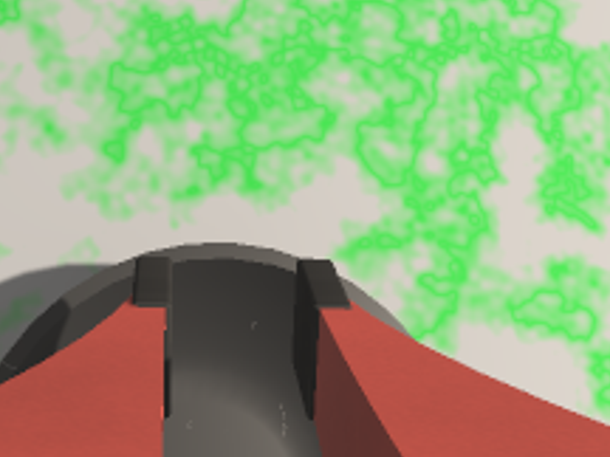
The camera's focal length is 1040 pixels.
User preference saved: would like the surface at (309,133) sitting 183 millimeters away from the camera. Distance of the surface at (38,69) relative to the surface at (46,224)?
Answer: Estimated: 34 millimeters.
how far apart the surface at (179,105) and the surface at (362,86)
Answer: Around 43 millimeters, point to point.
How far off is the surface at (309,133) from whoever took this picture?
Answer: Depth: 232 millimeters.
